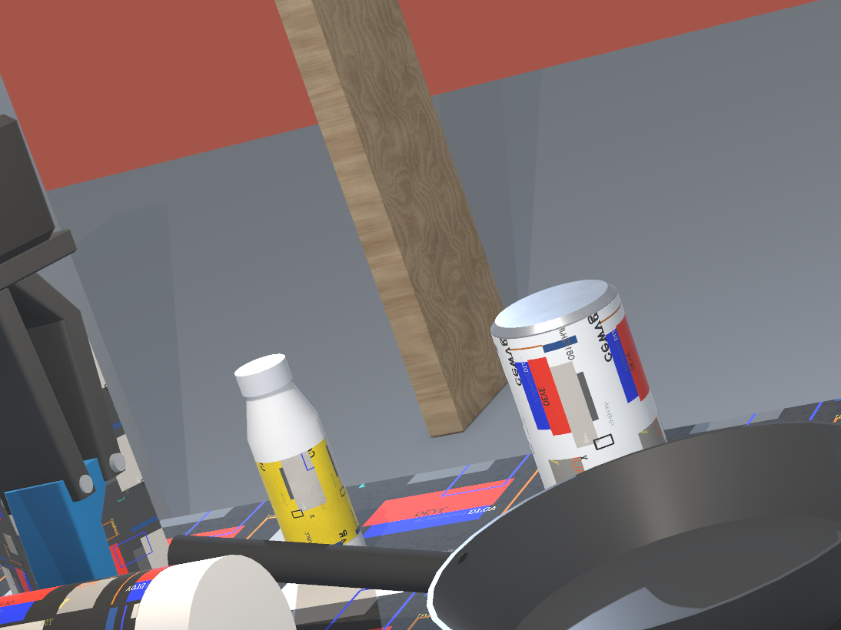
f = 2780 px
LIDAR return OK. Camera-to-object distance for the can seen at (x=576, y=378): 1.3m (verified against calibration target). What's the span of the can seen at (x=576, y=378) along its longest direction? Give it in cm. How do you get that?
Depth ≈ 130.0 cm (as stated)
Opposite edges: (546, 288), (606, 462)
Size in the image = √((606 − 546)² + (462 − 288)²) = 184 px
Physical size = depth × size in the image / focal length = 130.0 × 184 / 2780 = 8.6 cm
